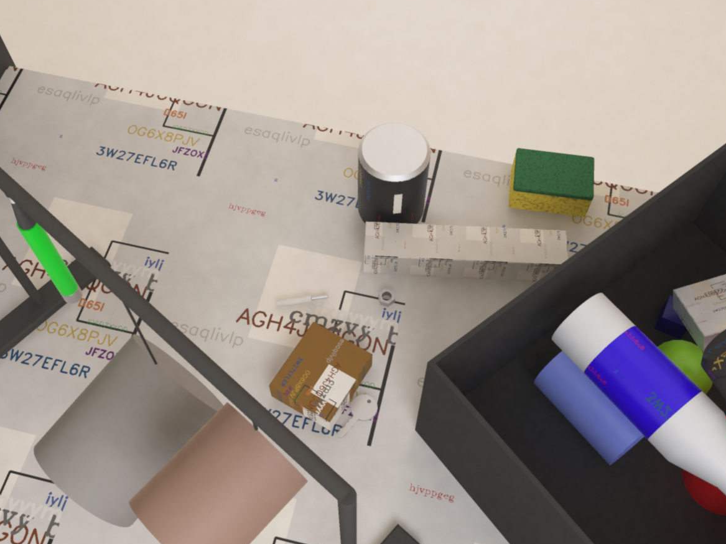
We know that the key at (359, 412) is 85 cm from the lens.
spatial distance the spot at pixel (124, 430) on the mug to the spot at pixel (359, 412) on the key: 31 cm
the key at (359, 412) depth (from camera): 85 cm
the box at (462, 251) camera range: 89.9 cm
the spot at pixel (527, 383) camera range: 86.6 cm
